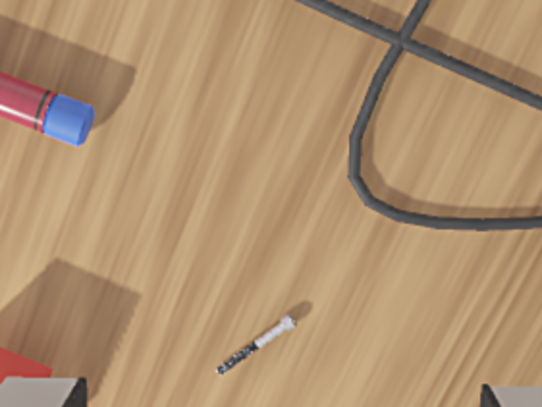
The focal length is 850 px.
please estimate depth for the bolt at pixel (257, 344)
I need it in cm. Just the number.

24.6

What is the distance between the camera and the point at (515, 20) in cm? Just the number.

22.9

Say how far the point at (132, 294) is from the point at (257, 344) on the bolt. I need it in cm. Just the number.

3.9

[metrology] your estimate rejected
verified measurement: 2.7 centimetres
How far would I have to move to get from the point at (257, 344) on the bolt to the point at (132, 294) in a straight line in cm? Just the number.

2.7

